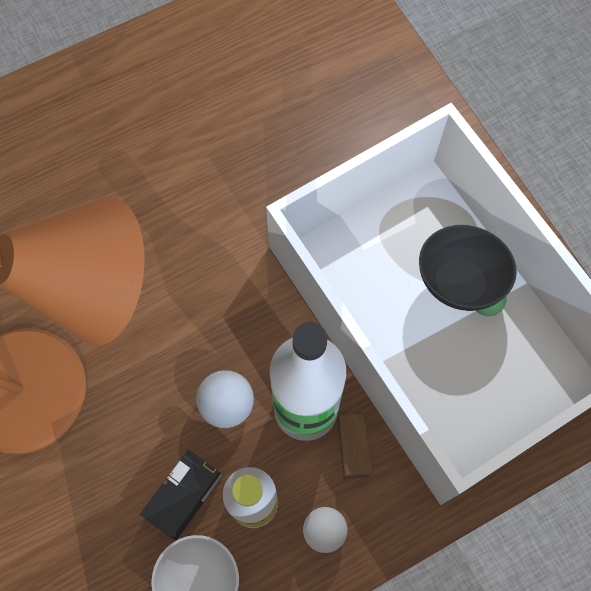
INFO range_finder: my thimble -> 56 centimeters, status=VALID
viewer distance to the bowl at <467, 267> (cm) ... 103
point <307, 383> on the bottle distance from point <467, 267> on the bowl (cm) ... 33
